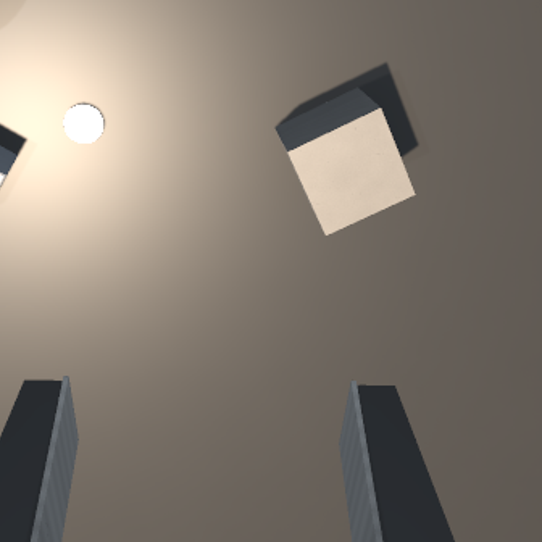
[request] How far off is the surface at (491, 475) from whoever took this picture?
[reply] 0.567 m
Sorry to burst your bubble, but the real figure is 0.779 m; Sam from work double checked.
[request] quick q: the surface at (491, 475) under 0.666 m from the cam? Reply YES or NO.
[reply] NO
